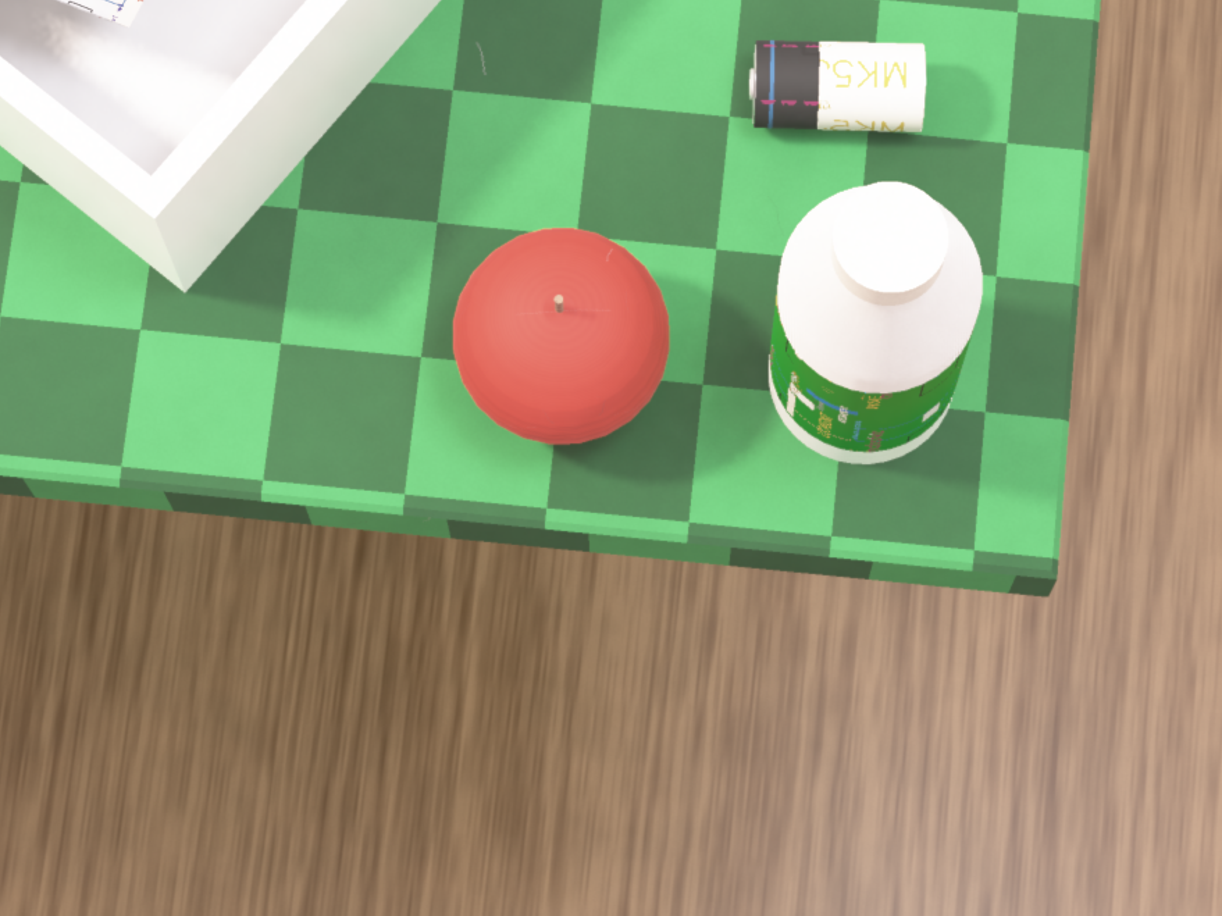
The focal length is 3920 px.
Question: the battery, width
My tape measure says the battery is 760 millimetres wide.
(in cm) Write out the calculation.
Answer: 760 millimetres can't be right, so I'll go by the picture.
Distance ≈ 115.3 cm
Edge pixels: (836, 128), (838, 42)
Span in the image = √((838 - 836)² + (128 - 42)²) = 86 px
True span = distance × span in the image / focal length = 115.3 × 86 / 3920 = 2.5 cm
